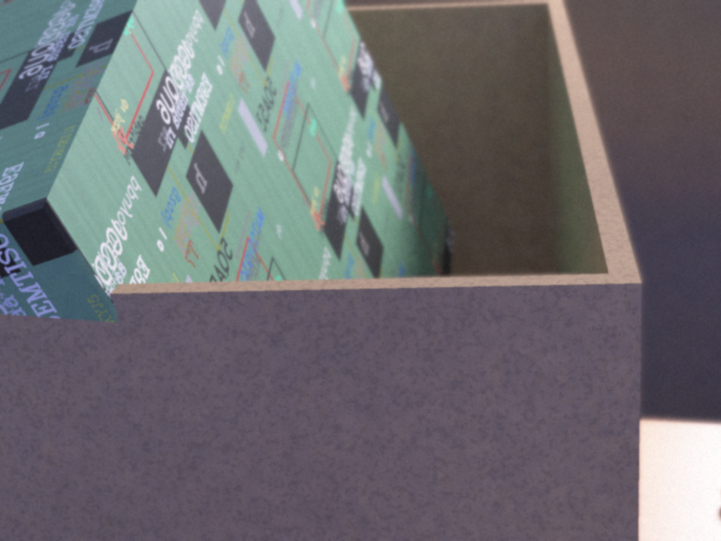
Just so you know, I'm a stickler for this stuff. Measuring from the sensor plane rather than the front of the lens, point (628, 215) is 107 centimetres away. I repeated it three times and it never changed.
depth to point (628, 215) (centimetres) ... 107
